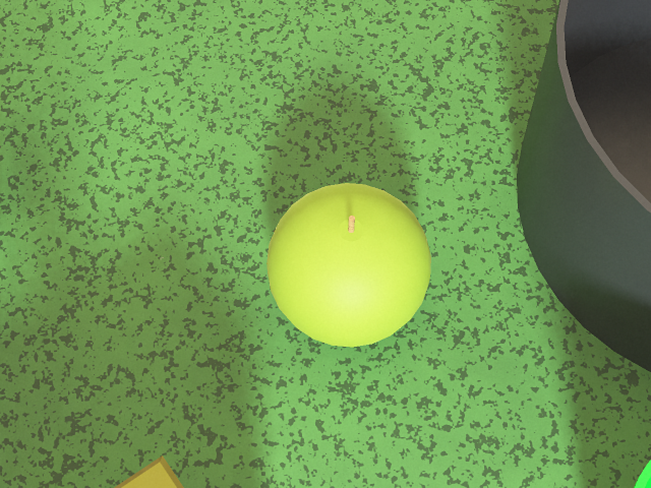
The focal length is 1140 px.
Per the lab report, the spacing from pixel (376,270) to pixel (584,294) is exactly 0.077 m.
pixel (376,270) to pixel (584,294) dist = 0.077 m
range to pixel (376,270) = 0.36 m
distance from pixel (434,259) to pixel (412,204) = 0.024 m
